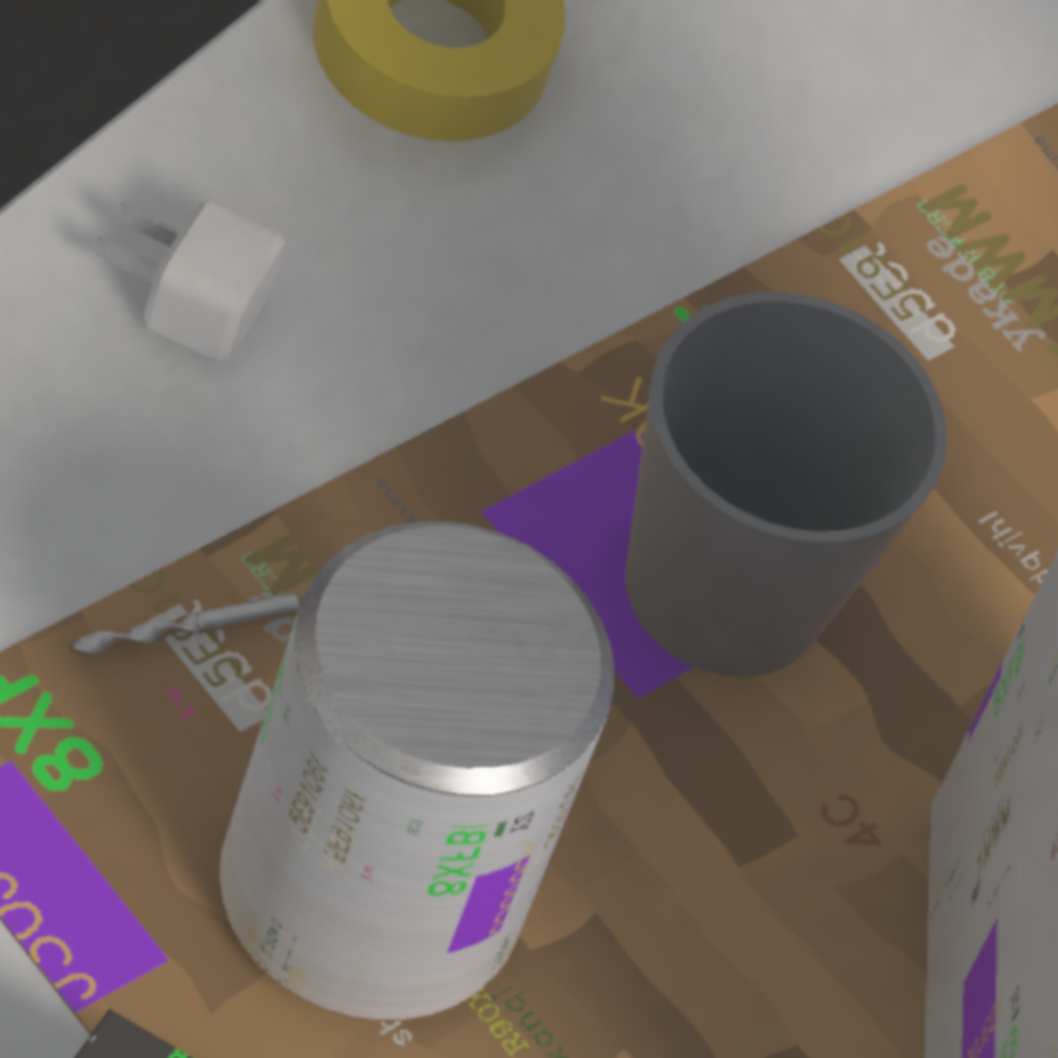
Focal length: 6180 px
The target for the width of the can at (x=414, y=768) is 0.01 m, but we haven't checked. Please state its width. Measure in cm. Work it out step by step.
Depth: about 141.3 cm
Edge pixels: (263, 721), (564, 822)
Size in pixels = sqrt((564 - 263)^2 + (822 - 721)^2) = 317 px
Physical size = depth * size in pixels / focal length = 141.3 * 317 / 6180 = 7.2 cm
